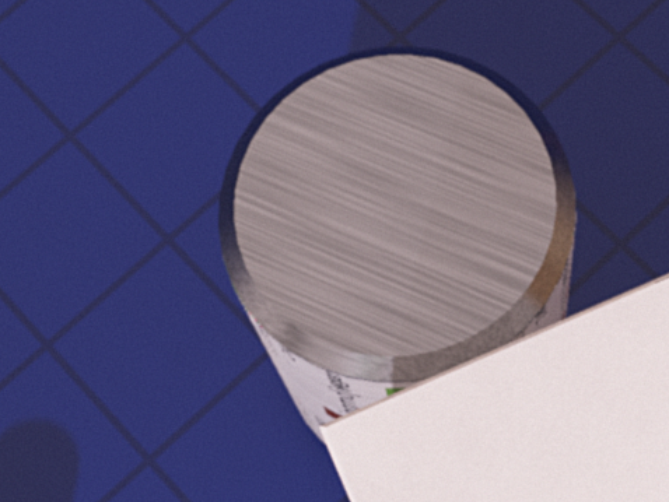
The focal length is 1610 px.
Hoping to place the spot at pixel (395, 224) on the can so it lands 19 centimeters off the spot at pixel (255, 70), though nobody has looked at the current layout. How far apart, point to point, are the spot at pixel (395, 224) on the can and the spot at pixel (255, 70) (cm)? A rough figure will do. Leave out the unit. 15
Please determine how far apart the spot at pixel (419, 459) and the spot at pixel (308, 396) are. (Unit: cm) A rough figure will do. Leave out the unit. 12
